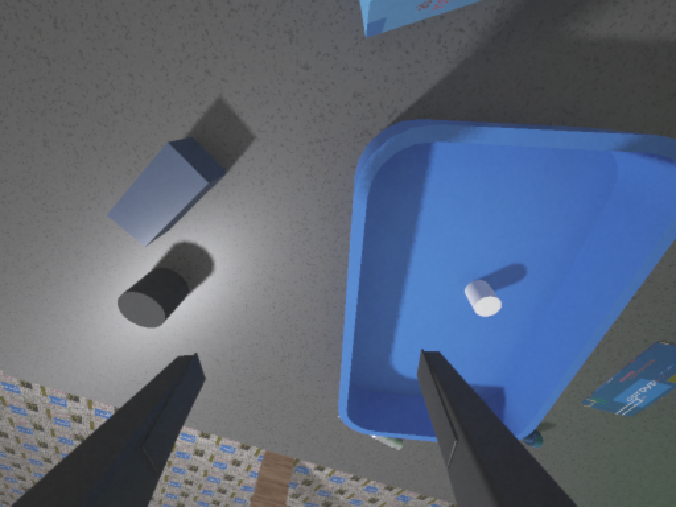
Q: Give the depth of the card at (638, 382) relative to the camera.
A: 0.226 metres
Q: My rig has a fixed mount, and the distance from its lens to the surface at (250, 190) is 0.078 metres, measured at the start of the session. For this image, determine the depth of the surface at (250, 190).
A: 0.078 metres
